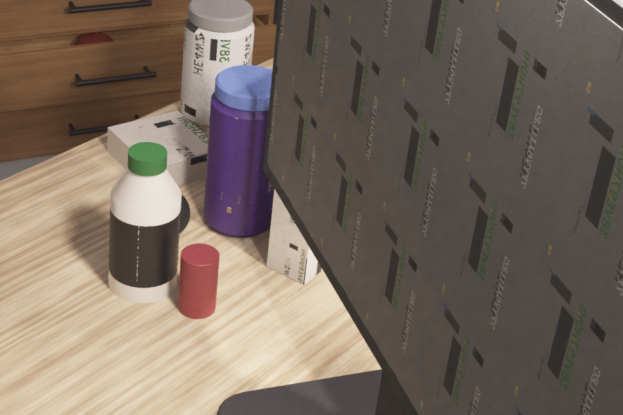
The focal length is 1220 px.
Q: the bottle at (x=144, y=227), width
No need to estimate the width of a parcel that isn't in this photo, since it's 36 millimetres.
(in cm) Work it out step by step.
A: Distance from the camera ≈ 94.9 cm
Edges: (109, 221), (179, 223)
Apparent size = √((179 - 109)² + (223 - 221)²) = 70 px
True size = distance from the camera · apparent size / focal length = 94.9 · 70 / 1220 = 5.4 cm
